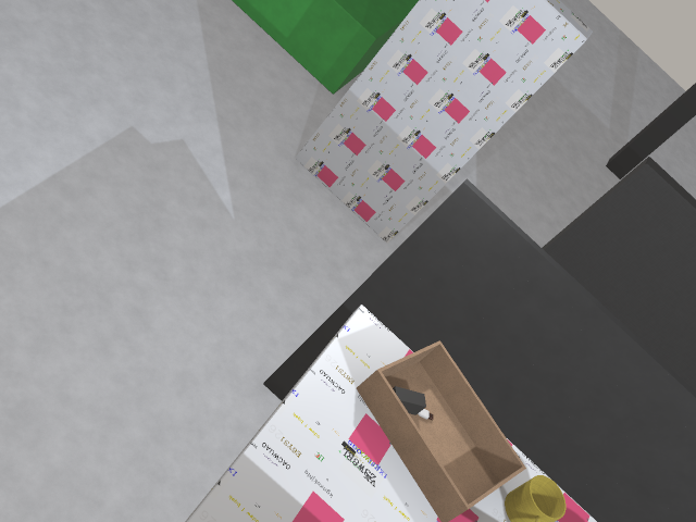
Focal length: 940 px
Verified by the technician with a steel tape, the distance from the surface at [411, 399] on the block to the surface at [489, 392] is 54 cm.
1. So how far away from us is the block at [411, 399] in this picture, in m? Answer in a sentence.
That's 1.81 m.
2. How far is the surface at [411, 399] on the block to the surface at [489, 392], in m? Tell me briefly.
0.54 m
